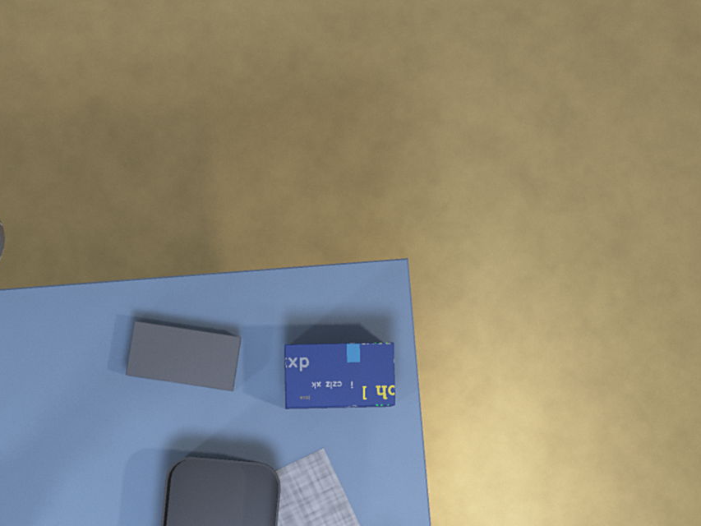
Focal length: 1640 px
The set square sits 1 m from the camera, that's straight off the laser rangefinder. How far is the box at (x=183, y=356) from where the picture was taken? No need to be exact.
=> Approximately 1.8 m.
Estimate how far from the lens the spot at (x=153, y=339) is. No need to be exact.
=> Approximately 1.8 m.
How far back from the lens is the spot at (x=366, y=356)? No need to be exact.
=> Approximately 1.7 m.
